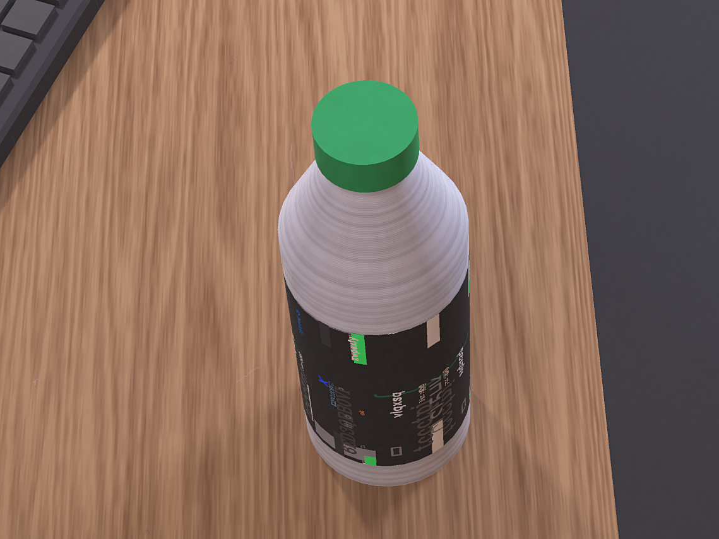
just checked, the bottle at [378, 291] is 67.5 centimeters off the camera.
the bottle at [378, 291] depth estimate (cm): 67.5
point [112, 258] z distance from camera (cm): 86.3
